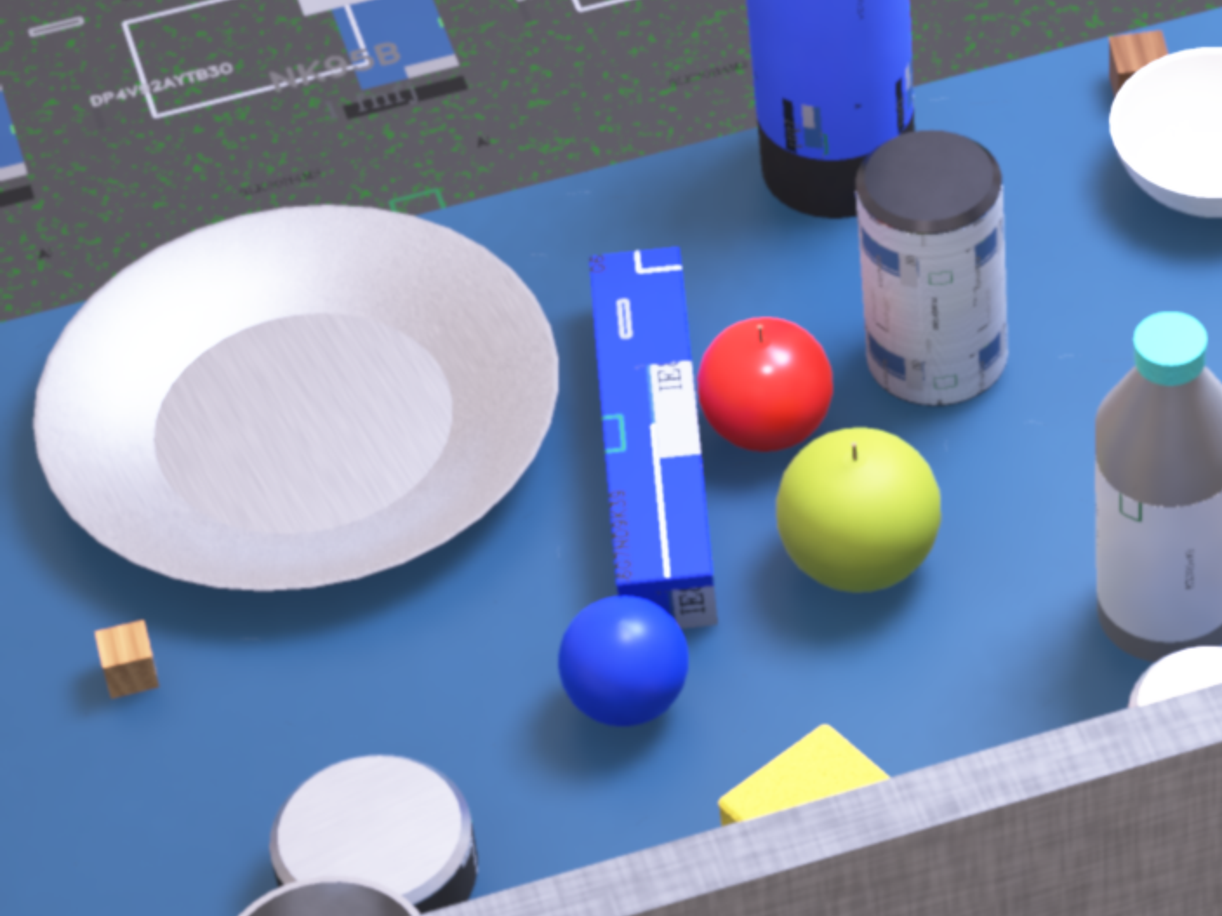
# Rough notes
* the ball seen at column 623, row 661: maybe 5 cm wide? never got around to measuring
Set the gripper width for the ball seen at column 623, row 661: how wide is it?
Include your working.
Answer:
Distance ≈ 199.2 cm
Opposite edges: (558, 661), (687, 661)
Span in pixels = 687 - 558 = 129 px
Focal length ≈ 4610 px
Real span = distance * span in pixels / focal length = 199.2 * 129 / 4610 = 5.6 cm
